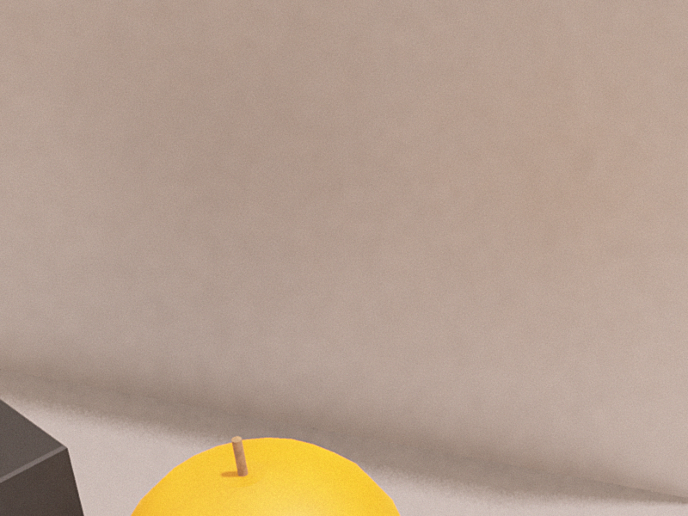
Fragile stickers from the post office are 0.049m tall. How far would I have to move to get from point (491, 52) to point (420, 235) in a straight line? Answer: 0.066m
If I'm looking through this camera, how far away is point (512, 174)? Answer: 0.539m
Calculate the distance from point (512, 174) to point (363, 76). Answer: 0.05m
